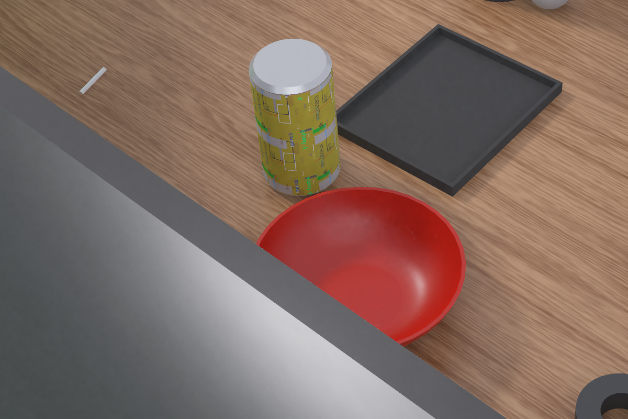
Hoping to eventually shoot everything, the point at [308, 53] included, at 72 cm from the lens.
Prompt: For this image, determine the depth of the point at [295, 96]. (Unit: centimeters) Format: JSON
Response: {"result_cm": 106.3}

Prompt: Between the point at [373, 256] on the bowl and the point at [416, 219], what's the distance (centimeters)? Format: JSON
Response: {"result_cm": 4.6}

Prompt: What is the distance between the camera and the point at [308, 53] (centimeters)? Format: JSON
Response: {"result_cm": 108.6}

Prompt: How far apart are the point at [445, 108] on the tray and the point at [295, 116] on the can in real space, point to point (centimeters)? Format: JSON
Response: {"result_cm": 18.2}

